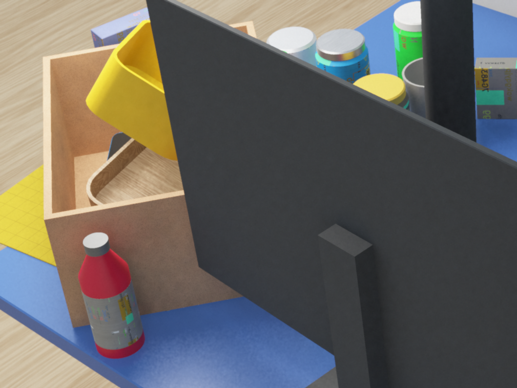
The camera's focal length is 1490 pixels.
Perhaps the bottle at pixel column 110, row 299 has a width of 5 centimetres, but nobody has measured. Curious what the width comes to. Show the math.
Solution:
Distance from the camera ≈ 178.3 cm
Endpoints: (84, 301), (133, 289)
Apparent span = √((133 - 84)² + (301 - 289)²) = 50 px
True span = distance from the camera · apparent span / focal length = 178.3 · 50 / 1490 = 6.0 cm
